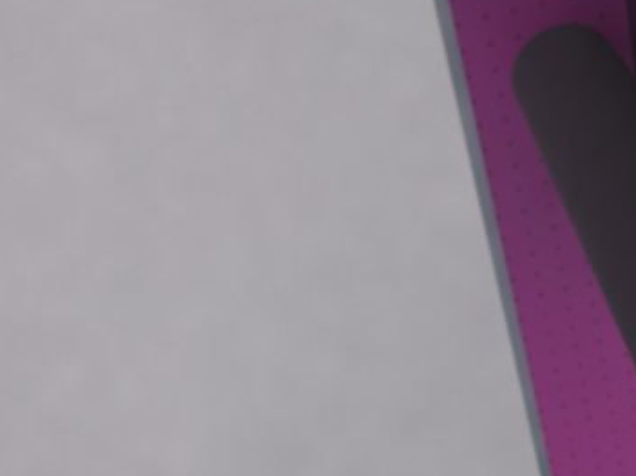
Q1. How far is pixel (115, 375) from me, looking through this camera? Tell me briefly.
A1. Looks like 0.162 m.

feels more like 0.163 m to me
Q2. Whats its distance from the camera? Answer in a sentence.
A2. It's about 0.162 m away.

